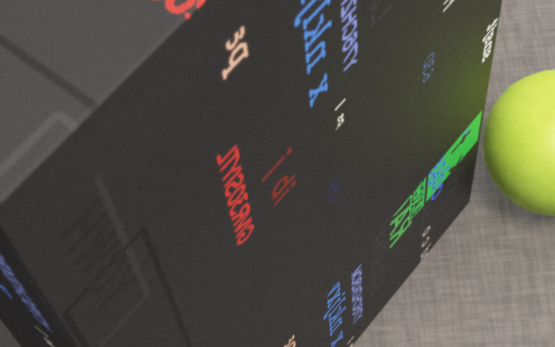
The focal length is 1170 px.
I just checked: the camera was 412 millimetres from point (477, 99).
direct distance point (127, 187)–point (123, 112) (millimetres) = 23
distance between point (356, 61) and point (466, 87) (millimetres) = 104
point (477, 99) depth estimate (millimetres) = 412
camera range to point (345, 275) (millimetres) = 400
